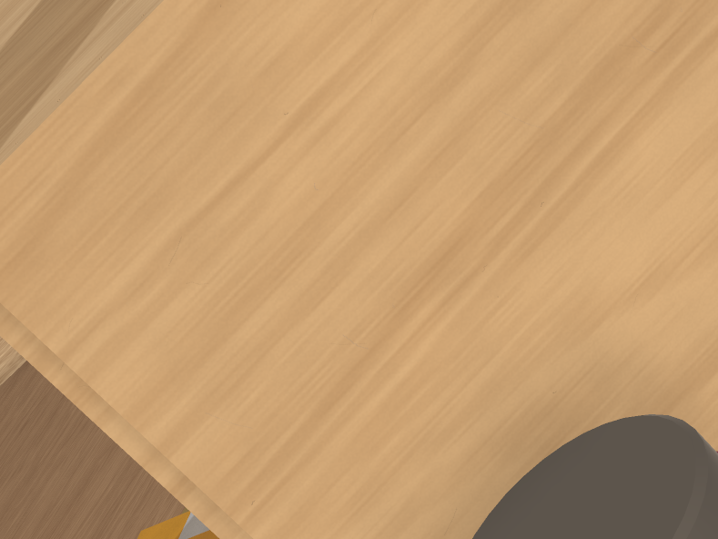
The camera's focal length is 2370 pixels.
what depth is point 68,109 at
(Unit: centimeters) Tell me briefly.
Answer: I'd estimate 56.2 centimeters.
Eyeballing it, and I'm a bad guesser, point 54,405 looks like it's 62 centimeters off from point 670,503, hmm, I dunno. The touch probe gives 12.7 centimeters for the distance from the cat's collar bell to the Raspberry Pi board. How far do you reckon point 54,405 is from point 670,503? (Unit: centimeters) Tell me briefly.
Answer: Roughly 364 centimeters.
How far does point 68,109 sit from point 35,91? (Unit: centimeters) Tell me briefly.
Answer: I'd say 2.8 centimeters.
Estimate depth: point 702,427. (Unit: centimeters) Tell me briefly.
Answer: Approximately 63.4 centimeters.
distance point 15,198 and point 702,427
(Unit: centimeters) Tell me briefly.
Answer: They're about 19.7 centimeters apart.
